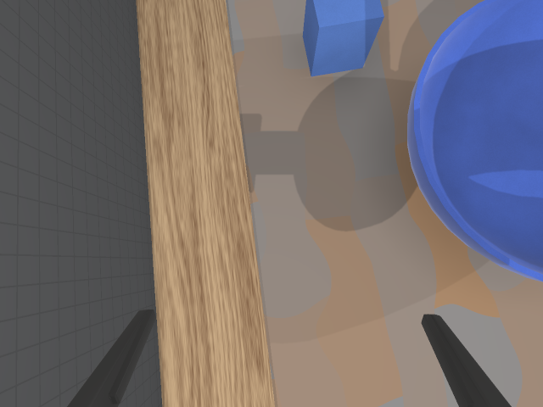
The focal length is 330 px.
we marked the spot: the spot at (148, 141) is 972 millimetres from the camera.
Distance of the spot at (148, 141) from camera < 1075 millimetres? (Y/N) Y
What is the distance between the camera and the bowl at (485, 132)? Approx. 225 millimetres
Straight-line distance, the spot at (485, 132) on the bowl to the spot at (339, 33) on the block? Approx. 123 millimetres
